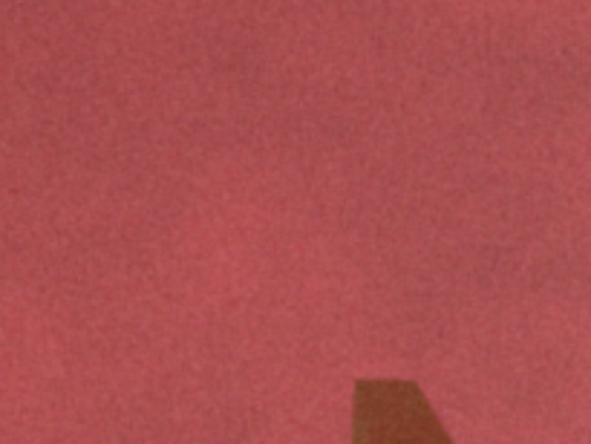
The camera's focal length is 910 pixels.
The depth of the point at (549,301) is 7.8 in.
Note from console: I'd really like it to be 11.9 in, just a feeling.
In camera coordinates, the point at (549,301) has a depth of 7.8 in.
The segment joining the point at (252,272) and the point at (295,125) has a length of 1.4 in.
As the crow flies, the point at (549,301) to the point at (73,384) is 4.3 in.
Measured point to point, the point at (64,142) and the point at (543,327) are 4.3 in apart.
